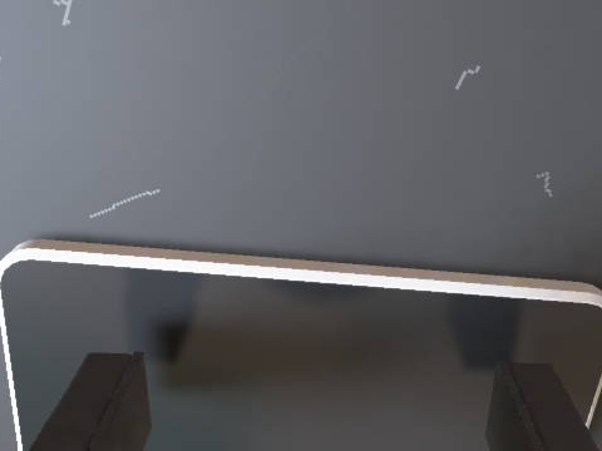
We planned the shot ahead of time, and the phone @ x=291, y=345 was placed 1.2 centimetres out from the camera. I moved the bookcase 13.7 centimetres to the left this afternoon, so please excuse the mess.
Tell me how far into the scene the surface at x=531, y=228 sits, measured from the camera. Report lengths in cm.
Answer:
14.5 centimetres
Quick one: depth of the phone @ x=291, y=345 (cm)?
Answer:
1.2 centimetres can't be right. It looks like about 15.1 centimetres.
